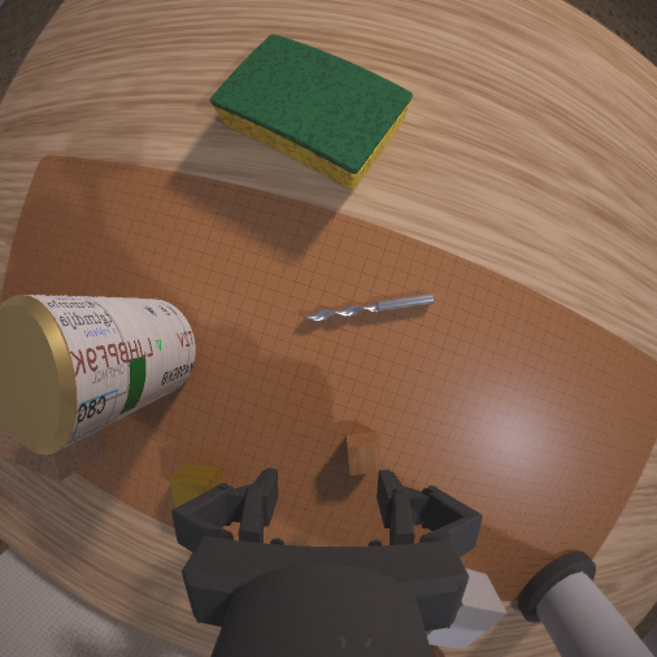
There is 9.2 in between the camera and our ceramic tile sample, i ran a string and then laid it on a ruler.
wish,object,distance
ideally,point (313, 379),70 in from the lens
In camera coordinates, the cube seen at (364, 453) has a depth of 7.5 in.
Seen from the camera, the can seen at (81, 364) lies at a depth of 3.8 in.
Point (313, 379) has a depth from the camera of 8.2 in.
